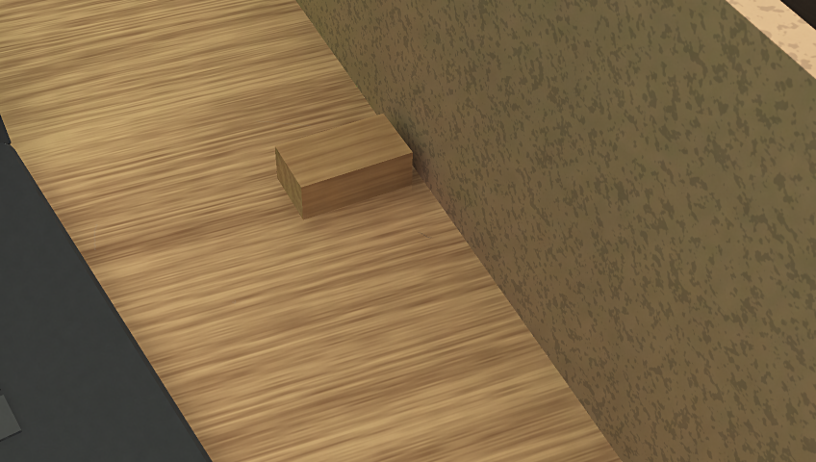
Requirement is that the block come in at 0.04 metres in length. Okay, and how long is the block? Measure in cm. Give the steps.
Distance from the camera ≈ 46.2 cm
Opposite edges: (282, 185), (406, 145)
Apparent span = √((406 - 282)² + (185 - 145)²) = 130 px
Focal length ≈ 1210 px
Physical span = distance from the camera × apparent span / focal length = 46.2 × 130 / 1210 = 5.0 cm
